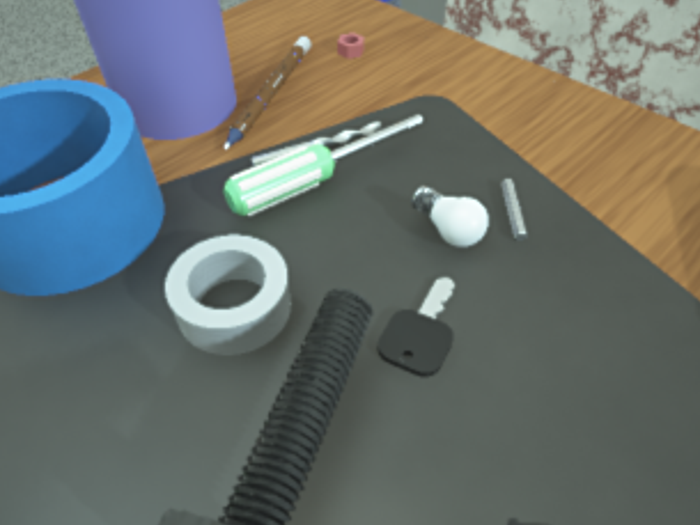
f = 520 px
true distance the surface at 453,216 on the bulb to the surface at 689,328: 0.107 metres.
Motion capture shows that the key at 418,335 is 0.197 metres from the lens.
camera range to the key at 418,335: 0.197 metres.
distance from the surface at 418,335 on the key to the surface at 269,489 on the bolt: 0.087 metres.
